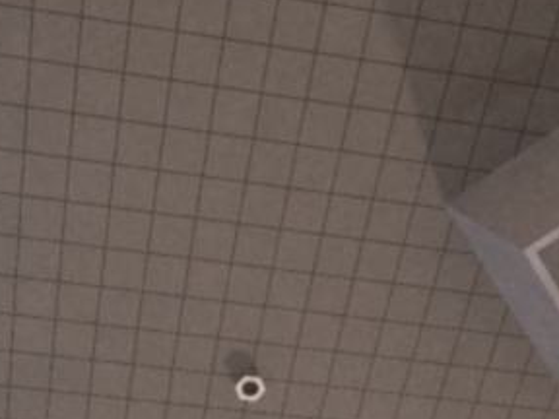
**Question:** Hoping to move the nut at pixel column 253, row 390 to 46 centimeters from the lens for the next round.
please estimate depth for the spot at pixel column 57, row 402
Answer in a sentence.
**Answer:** It's about 26.7 centimeters away.

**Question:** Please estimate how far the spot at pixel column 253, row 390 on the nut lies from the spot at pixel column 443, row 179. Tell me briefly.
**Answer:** 13.3 centimeters

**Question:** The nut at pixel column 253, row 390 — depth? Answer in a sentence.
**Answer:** Its depth is about 28.1 centimeters.

